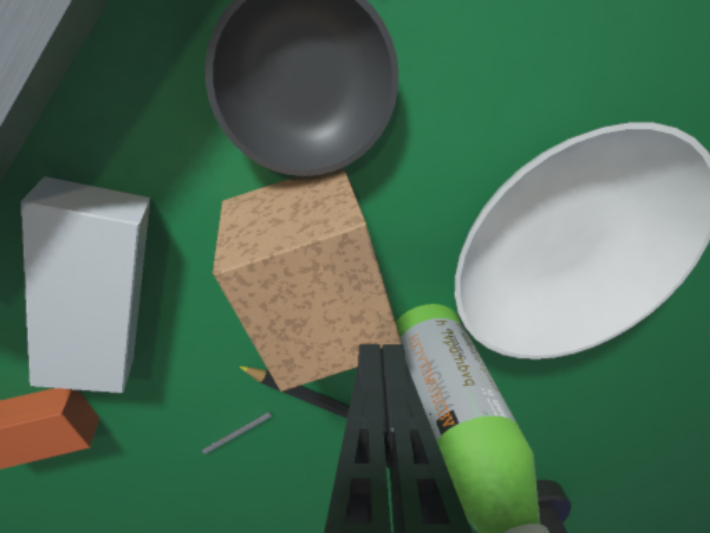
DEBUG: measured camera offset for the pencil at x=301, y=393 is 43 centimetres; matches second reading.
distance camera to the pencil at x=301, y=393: 43 centimetres.
